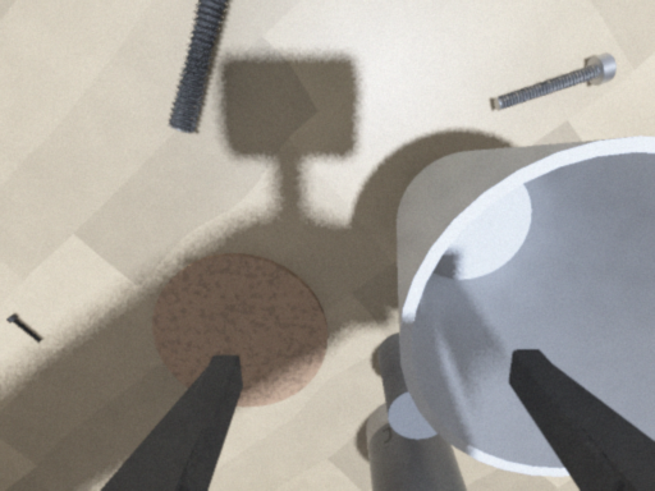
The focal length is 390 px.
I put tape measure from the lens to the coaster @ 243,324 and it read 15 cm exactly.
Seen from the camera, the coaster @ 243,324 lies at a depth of 15 cm.
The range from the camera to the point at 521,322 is 11.7 cm.
